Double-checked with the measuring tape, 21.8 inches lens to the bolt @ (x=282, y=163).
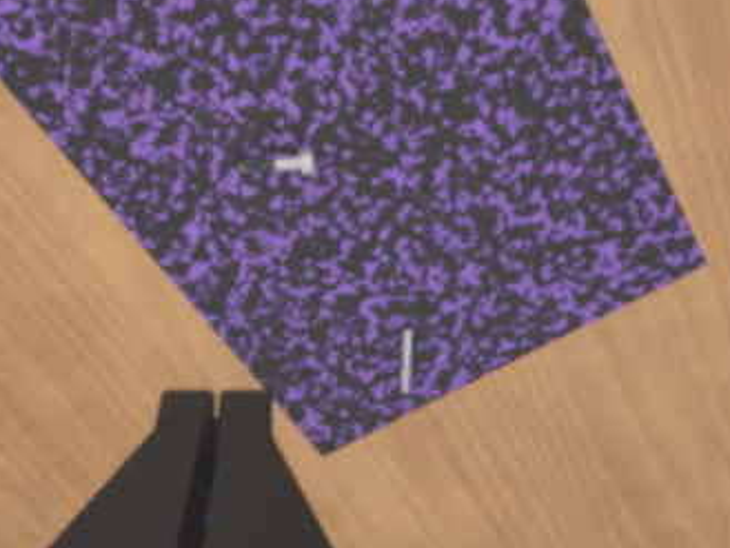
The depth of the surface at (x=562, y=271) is 25.7 inches.
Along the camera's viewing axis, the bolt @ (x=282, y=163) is 21.8 inches out.
